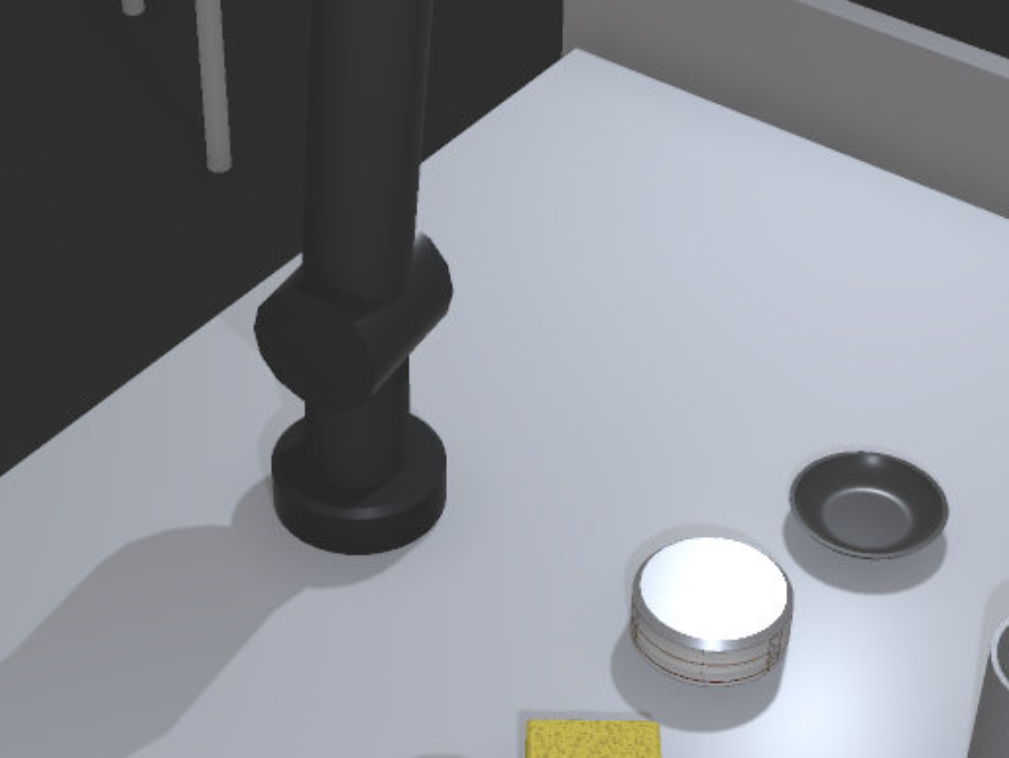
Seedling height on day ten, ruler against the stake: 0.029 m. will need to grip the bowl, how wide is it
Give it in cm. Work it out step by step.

Distance ≈ 137.8 cm
Edge pixels: (791, 505), (947, 505)
Span in pixels = 947 − 791 = 156 px
Focal length ≈ 2470 px
Actual span = distance × span in pixels / focal length = 137.8 × 156 / 2470 = 8.7 cm
